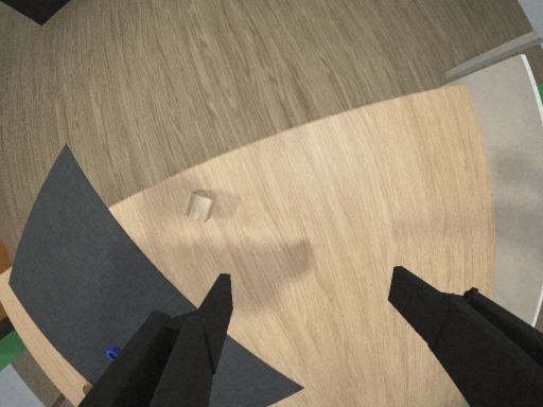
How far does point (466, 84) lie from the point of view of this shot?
0.234 m
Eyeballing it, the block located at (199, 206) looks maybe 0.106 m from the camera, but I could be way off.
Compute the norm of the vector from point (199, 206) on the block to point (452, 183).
0.323 m
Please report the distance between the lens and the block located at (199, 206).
0.219 m
